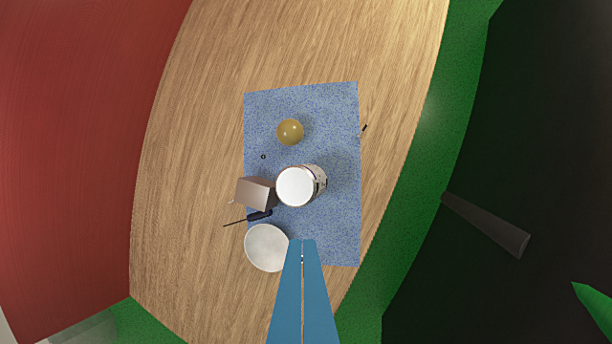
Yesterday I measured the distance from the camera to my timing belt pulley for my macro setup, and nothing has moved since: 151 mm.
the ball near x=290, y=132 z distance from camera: 480 mm
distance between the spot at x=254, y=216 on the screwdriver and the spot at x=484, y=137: 905 mm
